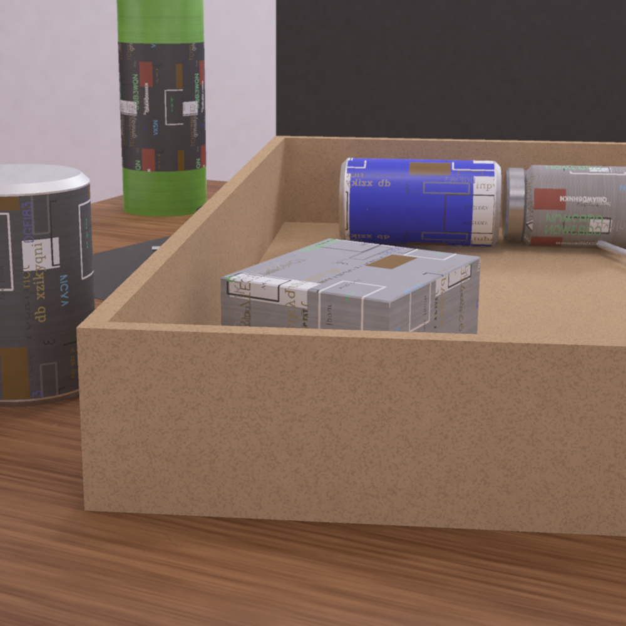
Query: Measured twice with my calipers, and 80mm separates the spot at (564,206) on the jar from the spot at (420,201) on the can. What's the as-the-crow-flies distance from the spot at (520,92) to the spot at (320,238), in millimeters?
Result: Approximately 363mm.
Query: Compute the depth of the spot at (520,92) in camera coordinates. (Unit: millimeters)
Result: Approximately 1015mm.
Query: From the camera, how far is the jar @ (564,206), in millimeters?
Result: Approximately 680mm.
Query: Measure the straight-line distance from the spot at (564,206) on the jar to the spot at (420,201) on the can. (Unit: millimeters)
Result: 80mm.
